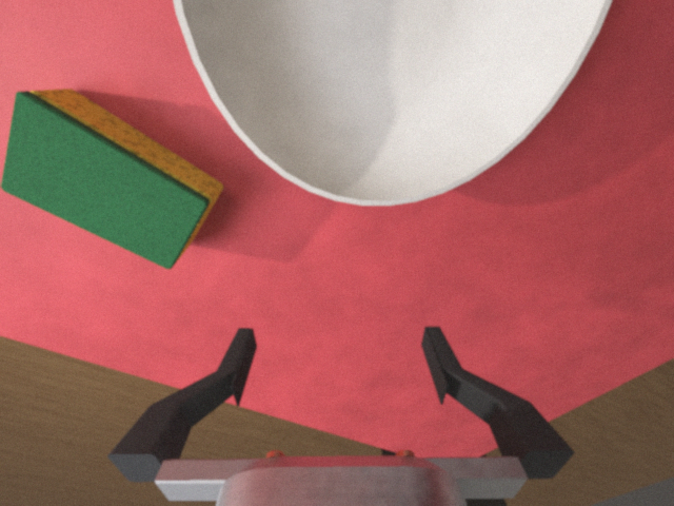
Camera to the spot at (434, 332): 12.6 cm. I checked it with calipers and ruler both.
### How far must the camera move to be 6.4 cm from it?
6.2 cm.

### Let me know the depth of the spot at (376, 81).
15.5 cm.

